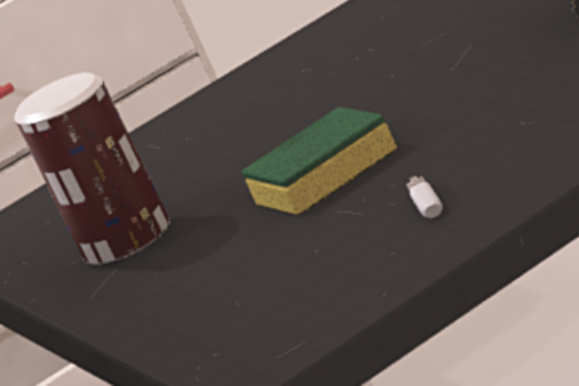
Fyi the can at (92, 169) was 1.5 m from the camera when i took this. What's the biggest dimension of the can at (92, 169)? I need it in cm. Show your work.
Distance = 150.0 cm (given)
Opposite edges: (51, 85), (136, 255)
Size in pixels = sqrt((136 - 51)^2 + (255 - 85)^2) = 190 px
Focal length: about 2500 px
True size = distance * size in pixels / focal length = 150.0 * 190 / 2500 = 11.4 cm
